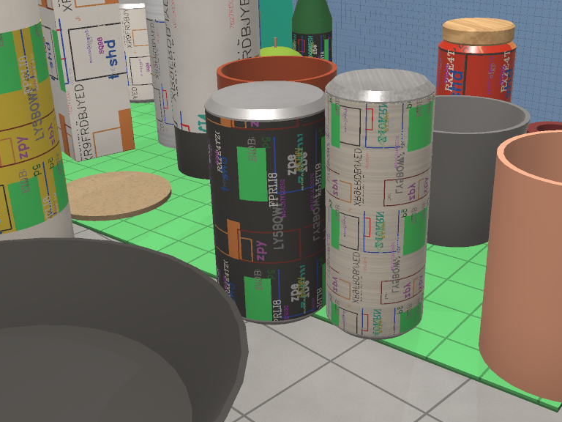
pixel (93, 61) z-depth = 640 millimeters.
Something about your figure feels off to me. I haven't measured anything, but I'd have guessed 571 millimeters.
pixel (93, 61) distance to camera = 640 millimeters.
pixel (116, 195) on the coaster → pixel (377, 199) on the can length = 283 millimeters.
